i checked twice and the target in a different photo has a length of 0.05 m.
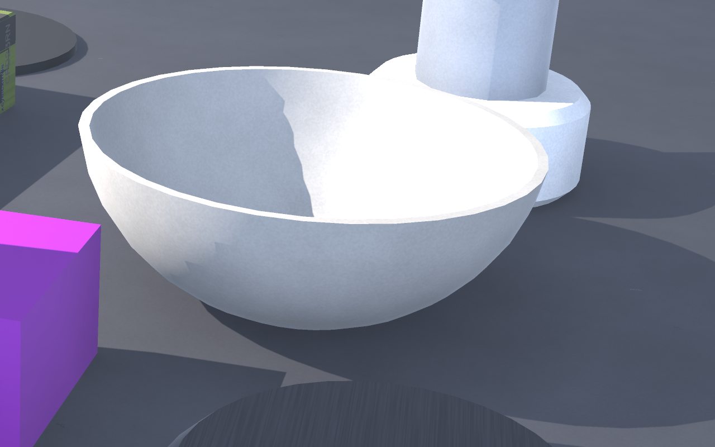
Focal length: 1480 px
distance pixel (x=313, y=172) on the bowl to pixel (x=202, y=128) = 0.04 m
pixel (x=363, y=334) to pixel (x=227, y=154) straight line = 0.09 m
